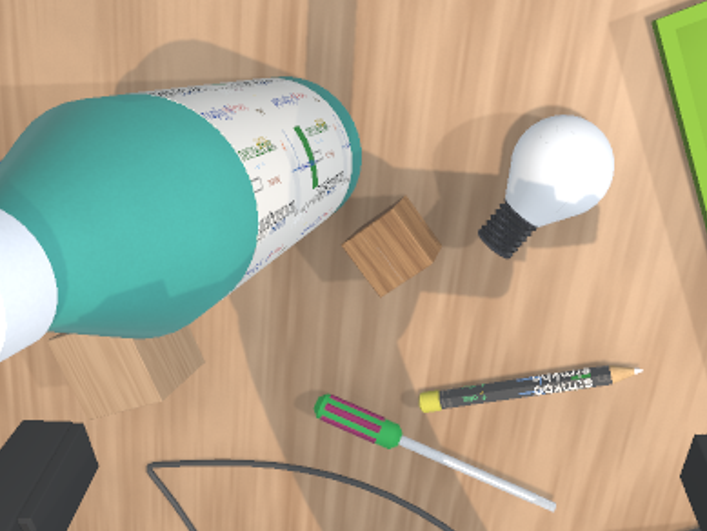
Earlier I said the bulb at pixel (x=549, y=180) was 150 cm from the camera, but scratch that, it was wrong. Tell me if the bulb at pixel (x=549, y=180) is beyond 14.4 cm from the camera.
yes
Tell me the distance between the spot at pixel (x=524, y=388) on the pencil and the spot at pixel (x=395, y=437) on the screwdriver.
It comes to 6.2 cm.
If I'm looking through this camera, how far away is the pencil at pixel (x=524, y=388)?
The camera is 28.2 cm from the pencil at pixel (x=524, y=388).
